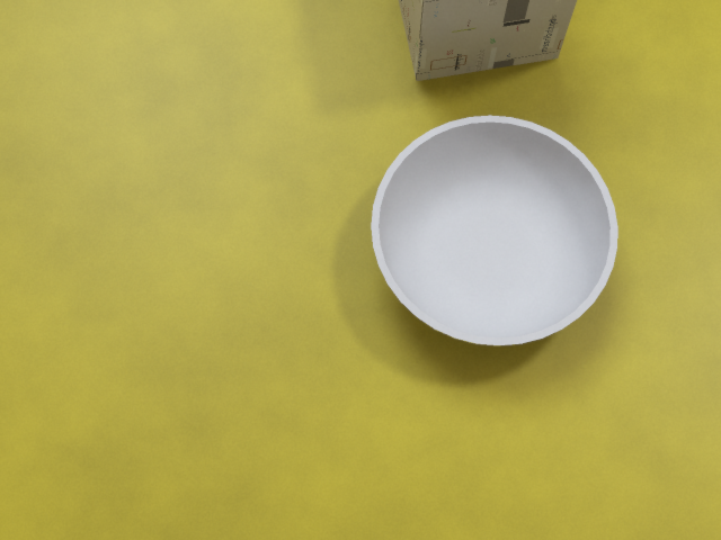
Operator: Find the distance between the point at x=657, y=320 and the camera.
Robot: About 462 mm.
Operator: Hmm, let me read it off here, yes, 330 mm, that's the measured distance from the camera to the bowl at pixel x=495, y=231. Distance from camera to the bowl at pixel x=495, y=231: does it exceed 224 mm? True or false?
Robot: True.
